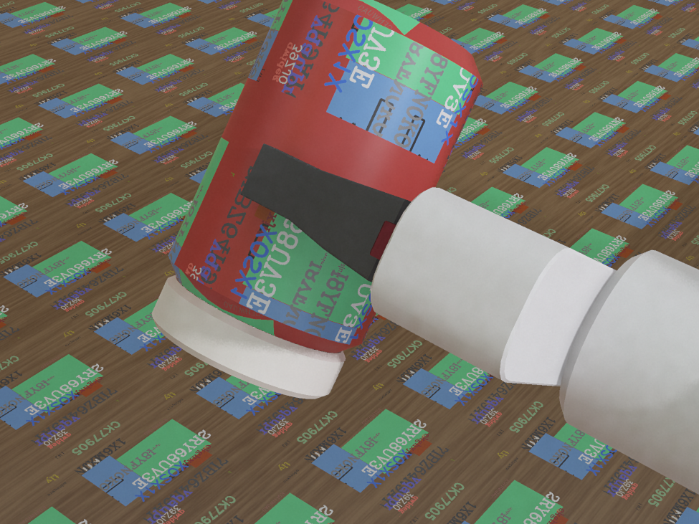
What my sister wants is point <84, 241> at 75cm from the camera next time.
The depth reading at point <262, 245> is 31cm.
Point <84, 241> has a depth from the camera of 164cm.
